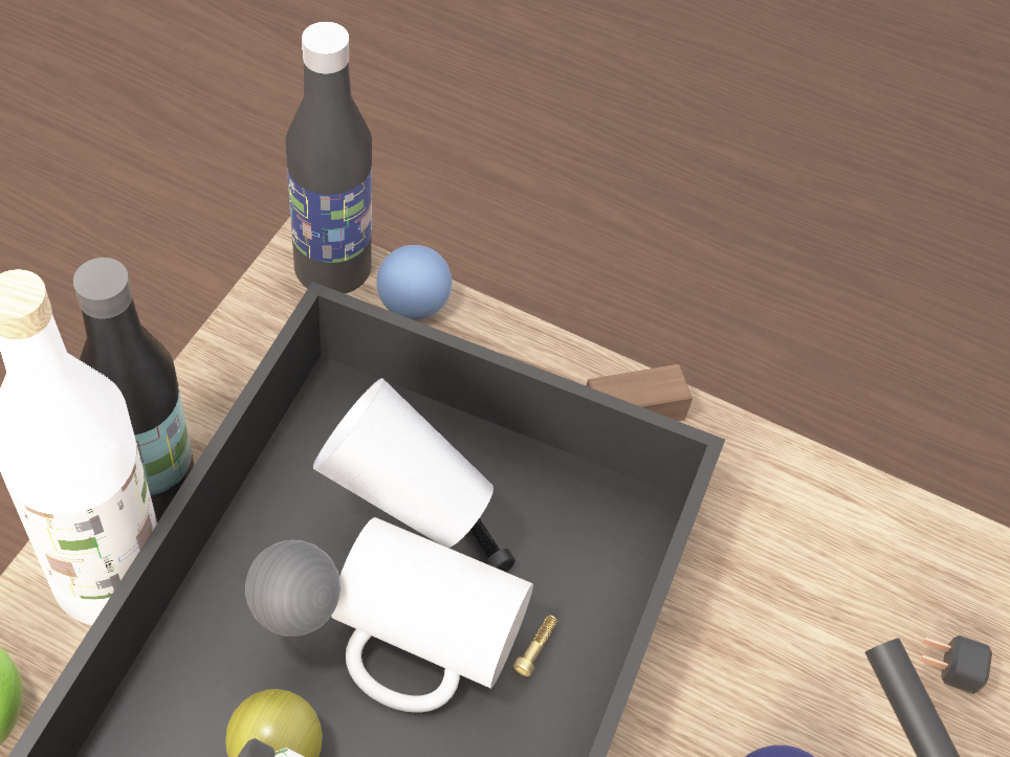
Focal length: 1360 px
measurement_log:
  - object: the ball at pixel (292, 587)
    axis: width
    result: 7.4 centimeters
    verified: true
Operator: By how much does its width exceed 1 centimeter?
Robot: 6.4 centimeters
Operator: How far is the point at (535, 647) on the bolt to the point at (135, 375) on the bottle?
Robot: 40.9 centimeters
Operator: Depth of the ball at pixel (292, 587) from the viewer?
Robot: 105.4 centimeters
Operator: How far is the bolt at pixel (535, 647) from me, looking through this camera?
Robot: 115.6 centimeters
